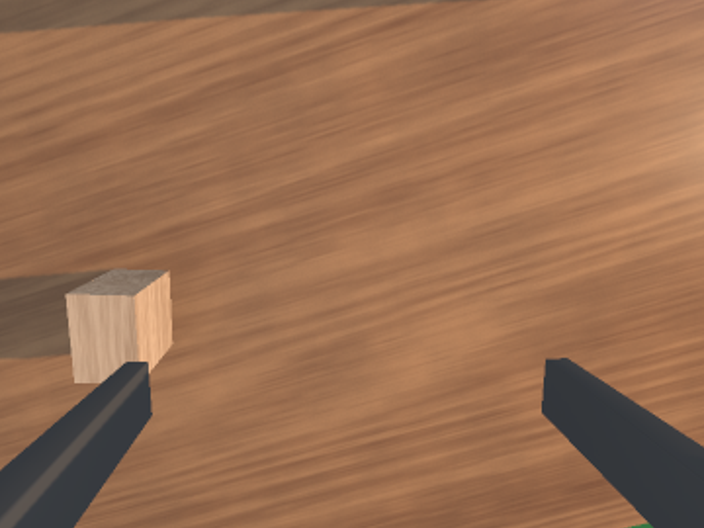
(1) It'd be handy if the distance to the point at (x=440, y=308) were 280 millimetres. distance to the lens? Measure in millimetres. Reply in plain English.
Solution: The point at (x=440, y=308) sits 231 millimetres from the camera.
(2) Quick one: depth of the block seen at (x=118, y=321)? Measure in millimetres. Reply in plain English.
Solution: The z-distance from the camera to the block seen at (x=118, y=321) is 174 millimetres.
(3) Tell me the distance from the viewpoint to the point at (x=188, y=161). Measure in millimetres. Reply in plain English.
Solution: Relative to the camera, the point at (x=188, y=161) sits at a depth of 199 millimetres.
